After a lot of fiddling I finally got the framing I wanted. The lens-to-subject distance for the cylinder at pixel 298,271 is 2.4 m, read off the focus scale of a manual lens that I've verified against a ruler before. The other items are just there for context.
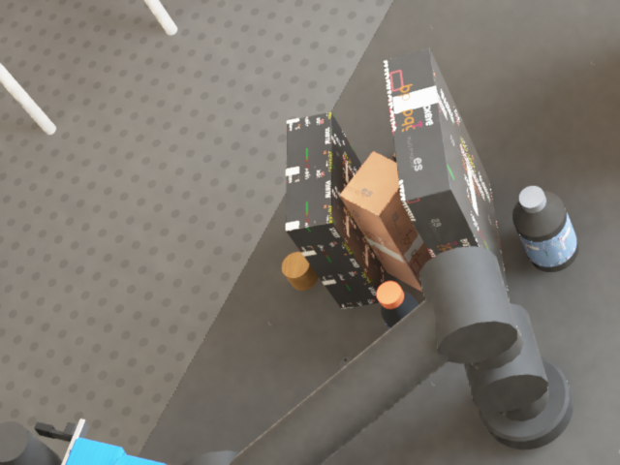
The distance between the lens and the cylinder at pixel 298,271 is 2.4 m.
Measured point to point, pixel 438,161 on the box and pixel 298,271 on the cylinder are 0.47 m apart.
